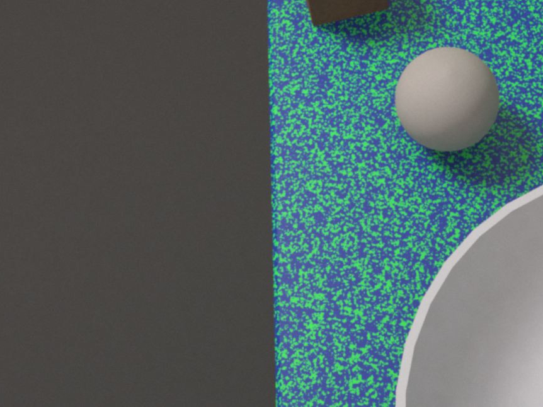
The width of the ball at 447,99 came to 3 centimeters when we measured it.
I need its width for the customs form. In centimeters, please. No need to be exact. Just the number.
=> 3
